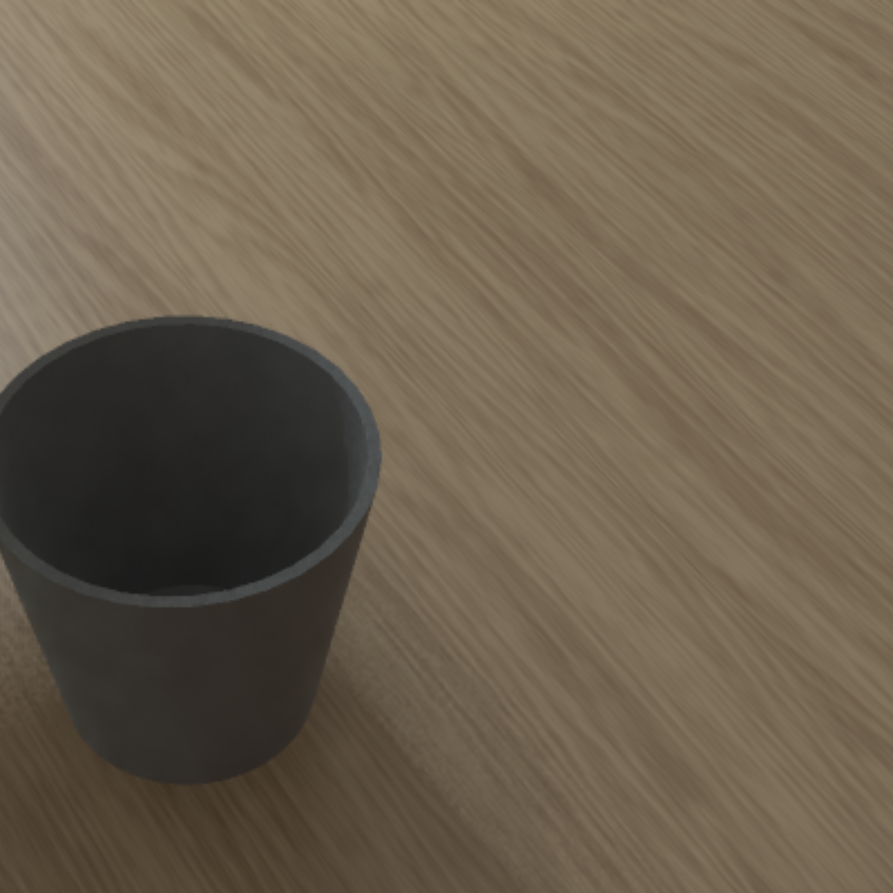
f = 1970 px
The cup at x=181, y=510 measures 85mm across.
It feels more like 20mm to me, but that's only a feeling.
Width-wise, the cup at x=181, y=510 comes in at 85mm.
